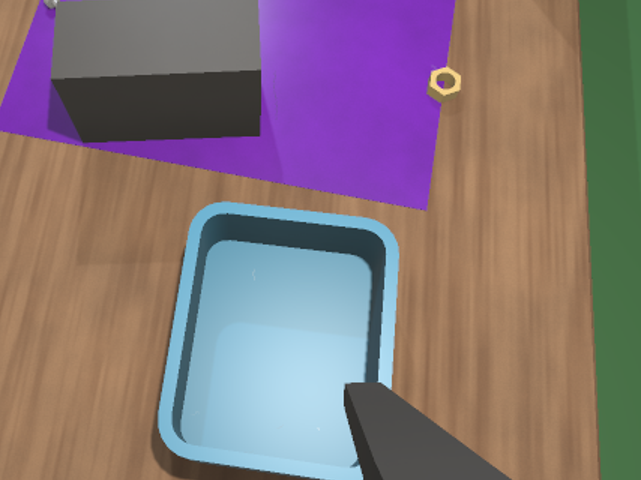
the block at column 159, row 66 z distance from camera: 32.2 cm
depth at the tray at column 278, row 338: 35 cm
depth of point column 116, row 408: 33.4 cm
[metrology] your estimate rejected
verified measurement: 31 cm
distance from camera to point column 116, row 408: 31 cm
